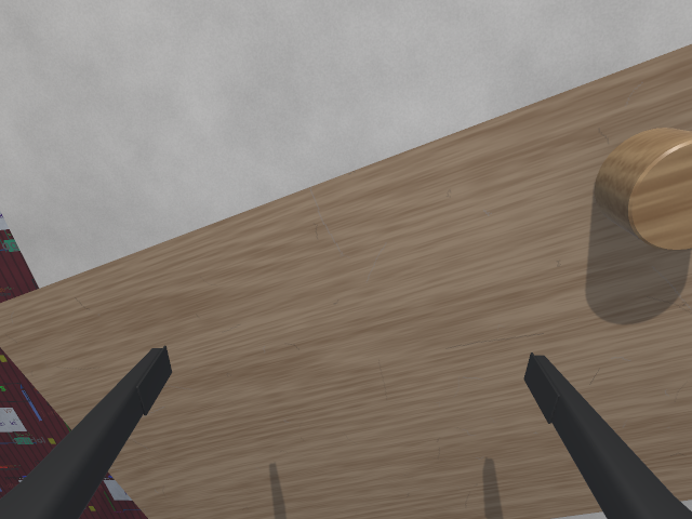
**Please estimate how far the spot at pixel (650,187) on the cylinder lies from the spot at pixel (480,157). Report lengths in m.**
0.055

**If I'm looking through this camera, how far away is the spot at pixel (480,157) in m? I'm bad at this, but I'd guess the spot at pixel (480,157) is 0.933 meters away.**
0.152

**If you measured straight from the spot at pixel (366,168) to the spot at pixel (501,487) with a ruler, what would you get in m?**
0.196

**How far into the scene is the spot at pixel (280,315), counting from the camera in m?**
0.191

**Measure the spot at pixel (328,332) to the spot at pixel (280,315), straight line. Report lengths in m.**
0.025

